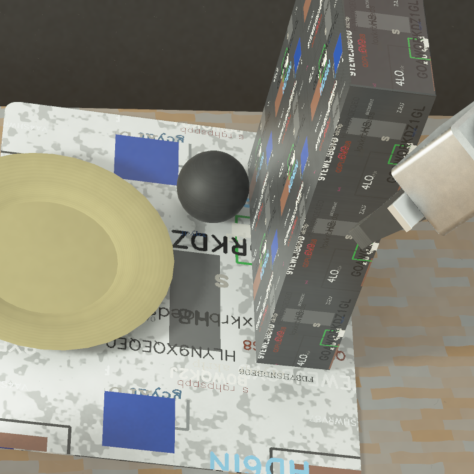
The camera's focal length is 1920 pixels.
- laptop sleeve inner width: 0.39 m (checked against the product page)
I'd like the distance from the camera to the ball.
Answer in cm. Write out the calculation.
True span ≈ 5.6 cm
Edges: (176, 186), (249, 186)
Apparent span = 249 - 176 = 73 px
Distance = focal length × true span / apparent span = 1920 × 5.6 / 73 = 147.3 cm
